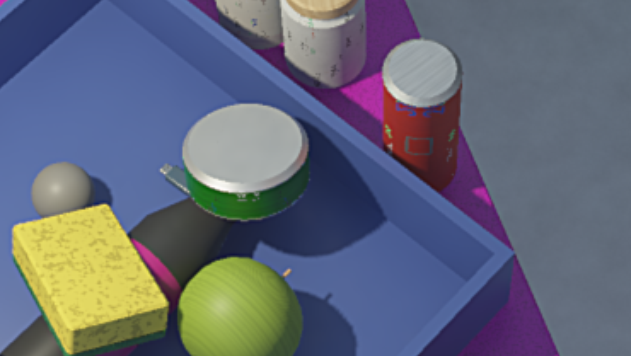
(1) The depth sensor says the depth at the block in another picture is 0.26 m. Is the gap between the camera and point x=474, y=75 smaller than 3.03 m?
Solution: Yes
